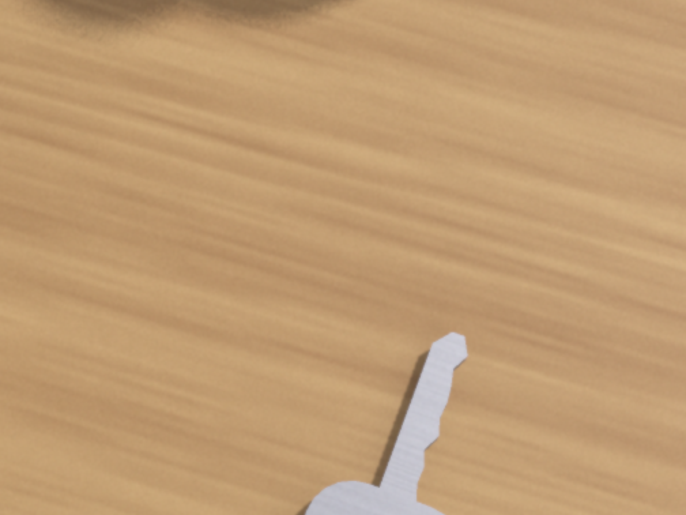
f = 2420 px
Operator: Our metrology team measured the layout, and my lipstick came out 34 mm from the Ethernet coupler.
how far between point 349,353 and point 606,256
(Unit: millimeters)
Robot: 47 mm
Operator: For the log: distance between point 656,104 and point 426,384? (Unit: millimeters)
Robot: 66 mm
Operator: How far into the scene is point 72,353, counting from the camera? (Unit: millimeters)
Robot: 401 mm
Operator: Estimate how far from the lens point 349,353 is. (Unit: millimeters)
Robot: 405 mm
